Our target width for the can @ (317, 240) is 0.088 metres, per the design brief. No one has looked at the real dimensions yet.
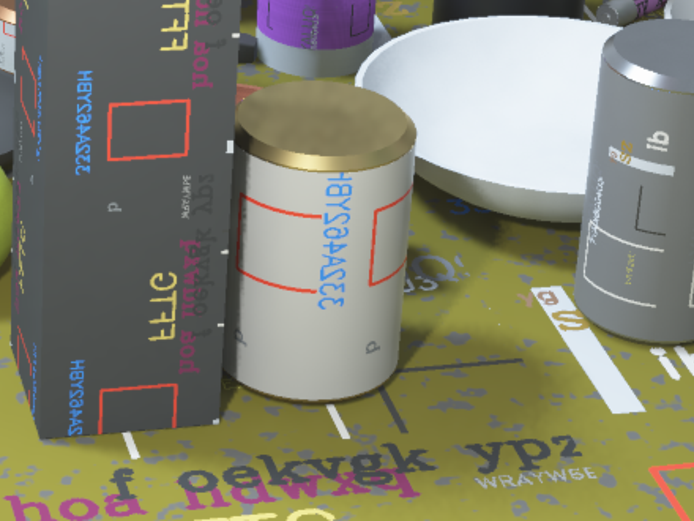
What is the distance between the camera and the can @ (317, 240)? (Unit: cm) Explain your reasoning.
Physical size ≈ 6.9 cm
Opposite edges: (230, 238), (406, 247)
Size in pixels = √((406 - 230)² + (247 - 238)²) = 176 px
Focal length ≈ 2850 px
Distance = focal length × physical size / size in pixels = 2850 × 6.9 / 176 = 111.7 cm
